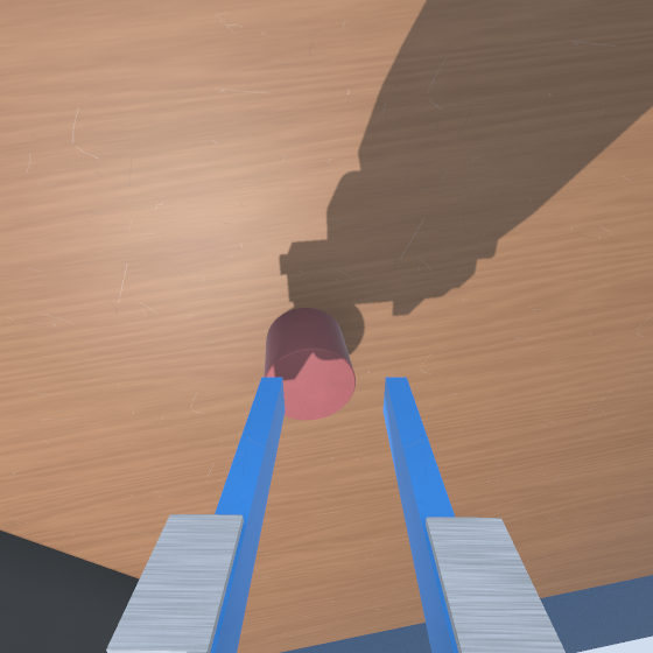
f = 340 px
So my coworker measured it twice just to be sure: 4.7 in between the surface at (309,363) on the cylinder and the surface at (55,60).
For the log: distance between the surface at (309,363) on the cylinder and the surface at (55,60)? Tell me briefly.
Based on your figure, 4.7 in.
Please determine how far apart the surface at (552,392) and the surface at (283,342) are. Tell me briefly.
6.4 in
